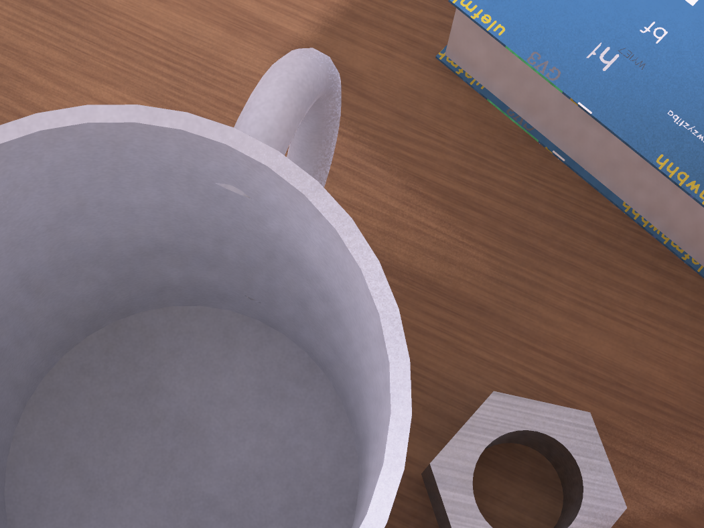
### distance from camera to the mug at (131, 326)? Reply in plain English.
Its depth is about 0.269m.

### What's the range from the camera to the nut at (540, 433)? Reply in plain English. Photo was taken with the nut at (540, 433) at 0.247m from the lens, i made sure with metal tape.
0.247m, going by the figure you gave.

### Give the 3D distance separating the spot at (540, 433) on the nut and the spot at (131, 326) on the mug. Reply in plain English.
Straight line: 0.1m.

